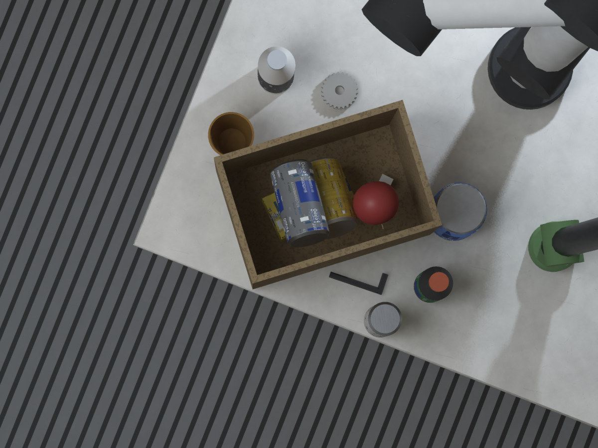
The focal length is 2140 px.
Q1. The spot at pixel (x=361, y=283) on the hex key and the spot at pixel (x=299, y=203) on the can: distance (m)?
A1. 0.26 meters

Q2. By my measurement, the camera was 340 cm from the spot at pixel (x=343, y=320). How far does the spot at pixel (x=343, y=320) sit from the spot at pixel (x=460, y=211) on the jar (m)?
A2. 0.27 meters

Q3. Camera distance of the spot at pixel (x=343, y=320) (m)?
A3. 3.4 meters

